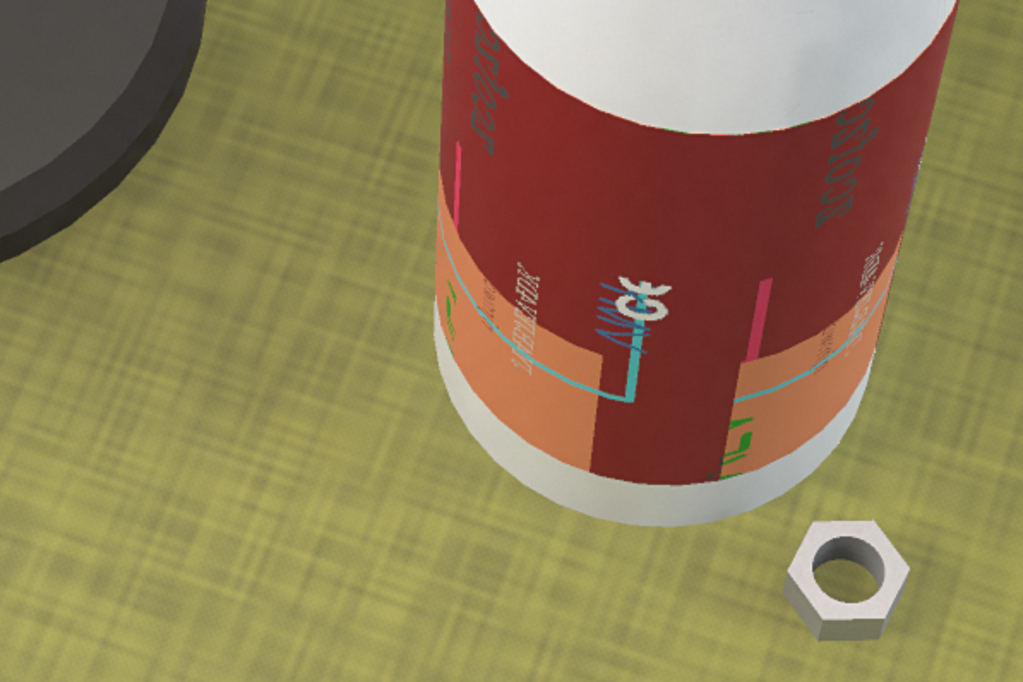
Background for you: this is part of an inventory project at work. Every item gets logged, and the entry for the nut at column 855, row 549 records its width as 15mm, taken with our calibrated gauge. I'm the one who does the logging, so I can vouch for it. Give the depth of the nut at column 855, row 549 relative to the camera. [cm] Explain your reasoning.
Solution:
Physical size ≈ 1.5 cm (from the question)
Edge pixels: (795, 555), (895, 605)
Apparent size = √((895 - 795)² + (605 - 555)²) = 112 px
Focal length ≈ 3950 px
Distance from the camera = focal length · physical size / apparent size = 3950 · 1.5 / 112 = 52.9 cm
